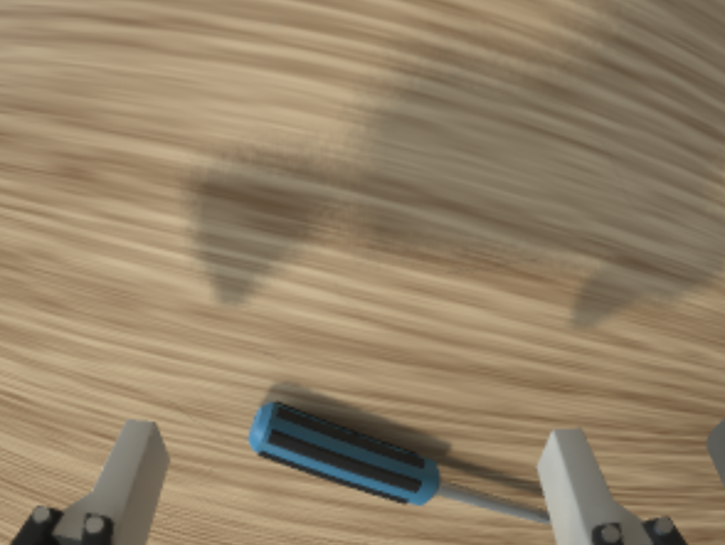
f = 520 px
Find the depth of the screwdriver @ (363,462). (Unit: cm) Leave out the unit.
18.2
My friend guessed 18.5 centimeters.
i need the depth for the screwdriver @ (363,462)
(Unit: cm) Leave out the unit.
18.2
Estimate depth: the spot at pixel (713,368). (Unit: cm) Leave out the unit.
17.4
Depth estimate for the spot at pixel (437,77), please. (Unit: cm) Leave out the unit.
12.5
